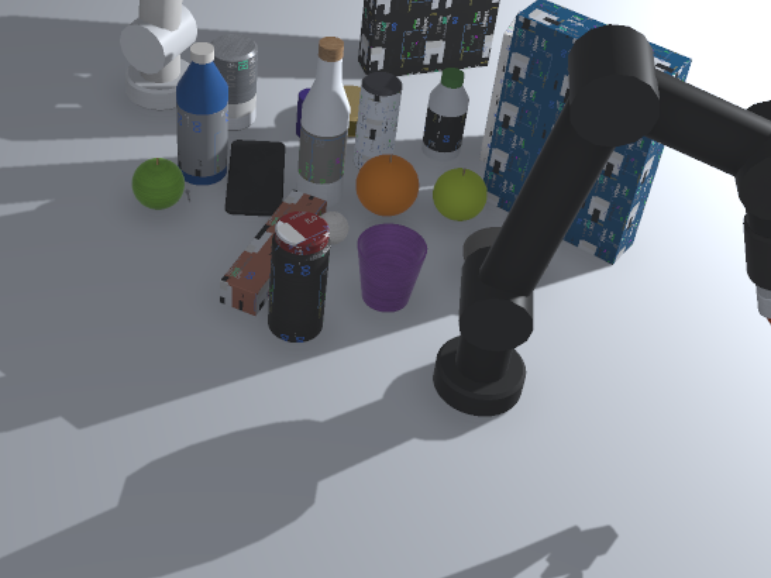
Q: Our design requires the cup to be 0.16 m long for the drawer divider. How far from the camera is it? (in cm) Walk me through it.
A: Physical span ≈ 10.2 cm
Edges: (391, 224), (391, 310)
Span in pixels = 310 − 224 = 86 px
Focal length ≈ 1190 px
Distance from the camera = focal length × physical span / span in pixels = 1190 × 10.2 / 86 = 141.1 cm
